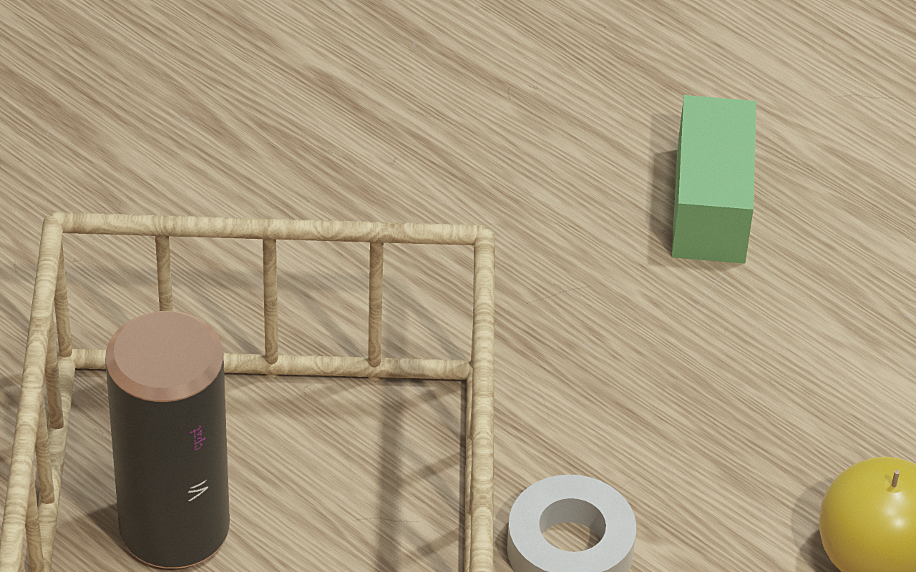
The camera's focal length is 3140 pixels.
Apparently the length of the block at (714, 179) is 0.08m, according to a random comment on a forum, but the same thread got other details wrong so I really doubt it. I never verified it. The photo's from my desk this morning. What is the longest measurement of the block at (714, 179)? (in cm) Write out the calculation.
Distance ≈ 164.8 cm
Edge pixels: (711, 260), (719, 98)
Apparent span = √((719 - 711)² + (260 - 98)²) = 162 px
True span = distance · apparent span / focal length = 164.8 · 162 / 3140 = 8.5 cm
